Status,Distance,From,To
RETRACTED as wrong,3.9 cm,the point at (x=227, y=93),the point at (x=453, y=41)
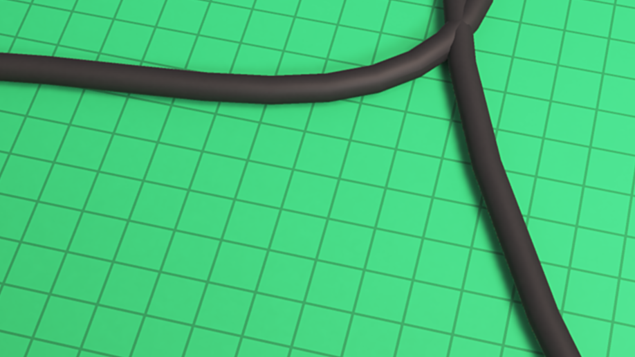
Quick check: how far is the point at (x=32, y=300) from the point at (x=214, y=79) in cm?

~5.8 cm

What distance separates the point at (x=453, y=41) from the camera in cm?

~28.6 cm

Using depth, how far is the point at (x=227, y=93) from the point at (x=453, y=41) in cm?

~4.8 cm

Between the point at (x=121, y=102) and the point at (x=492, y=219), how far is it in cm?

~8 cm

